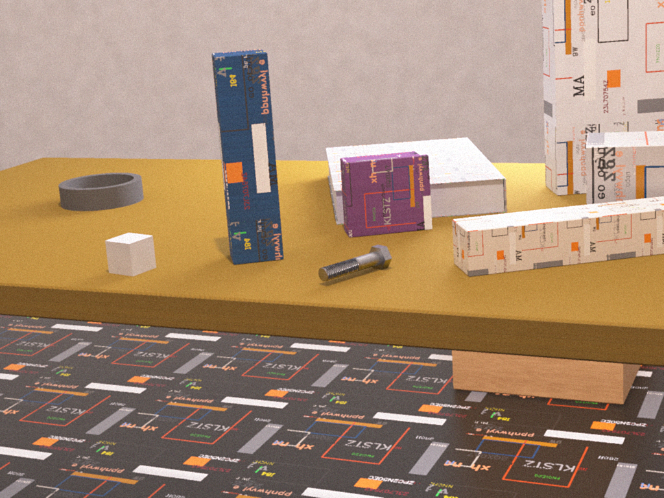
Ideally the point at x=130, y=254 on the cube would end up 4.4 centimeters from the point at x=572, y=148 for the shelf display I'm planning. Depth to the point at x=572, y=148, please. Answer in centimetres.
118.7cm
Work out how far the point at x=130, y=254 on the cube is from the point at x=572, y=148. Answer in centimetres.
46.9cm
